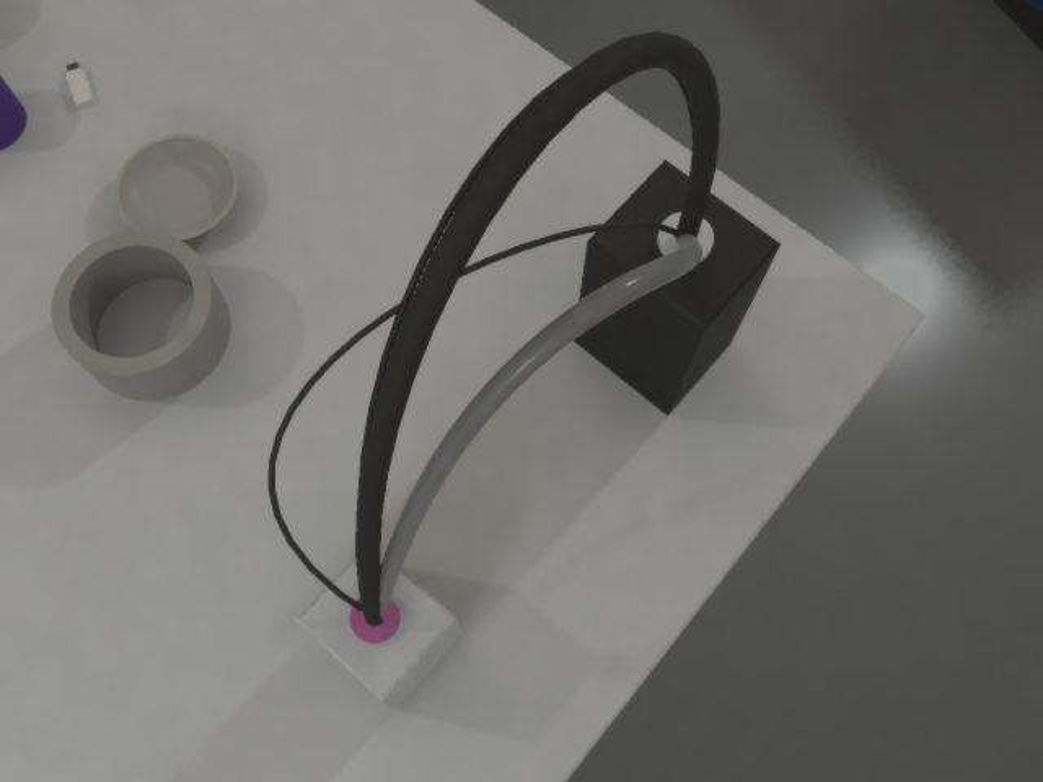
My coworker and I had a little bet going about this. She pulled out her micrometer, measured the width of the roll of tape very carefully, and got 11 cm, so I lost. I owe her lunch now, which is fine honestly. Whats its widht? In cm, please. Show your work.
Real size = 11.0 cm (given)
Answer: 11.0 cm
